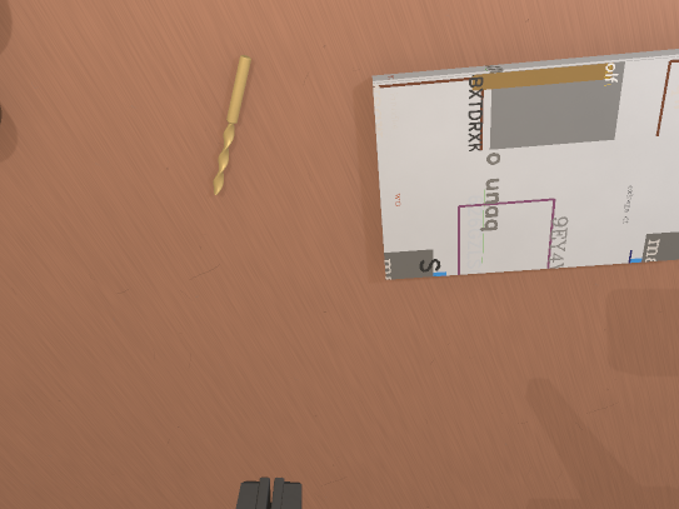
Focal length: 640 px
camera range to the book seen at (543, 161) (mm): 360
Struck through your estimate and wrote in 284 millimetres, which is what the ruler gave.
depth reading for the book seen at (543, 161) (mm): 284
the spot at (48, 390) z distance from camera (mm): 372
